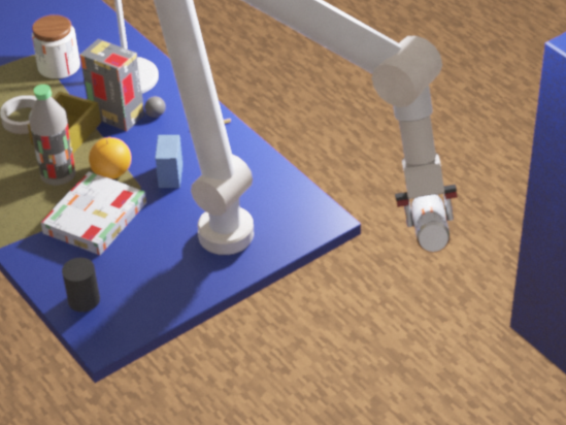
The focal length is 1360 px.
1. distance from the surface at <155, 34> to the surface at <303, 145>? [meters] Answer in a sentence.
Taking depth into account, the surface at <155, 34> and the surface at <303, 145> are 0.74 meters apart.
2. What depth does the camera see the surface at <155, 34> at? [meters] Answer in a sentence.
The z-distance from the camera to the surface at <155, 34> is 4.44 meters.
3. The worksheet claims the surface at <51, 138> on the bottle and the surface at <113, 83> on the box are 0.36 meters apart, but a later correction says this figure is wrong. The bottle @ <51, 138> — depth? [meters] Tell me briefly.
The depth of the bottle @ <51, 138> is 2.56 meters.
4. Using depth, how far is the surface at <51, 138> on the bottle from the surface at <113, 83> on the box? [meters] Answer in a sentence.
The vector from the surface at <51, 138> on the bottle to the surface at <113, 83> on the box has a length of 0.19 meters.
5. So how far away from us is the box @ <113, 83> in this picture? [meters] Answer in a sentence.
Relative to the camera, the box @ <113, 83> sits at a depth of 2.68 meters.
